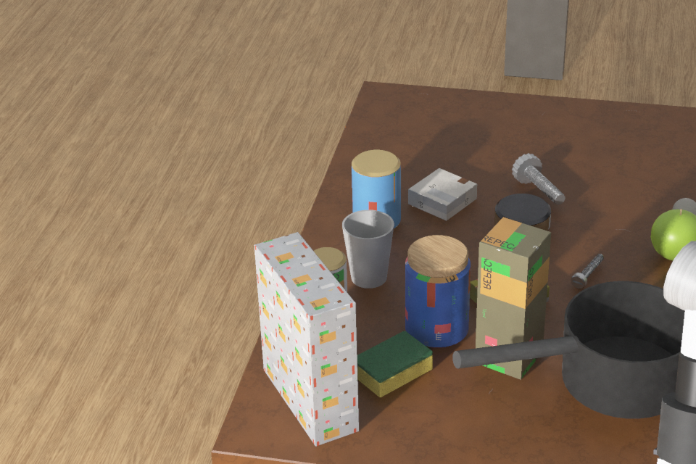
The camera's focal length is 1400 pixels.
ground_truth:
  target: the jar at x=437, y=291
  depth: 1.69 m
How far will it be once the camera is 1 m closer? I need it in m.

0.69 m

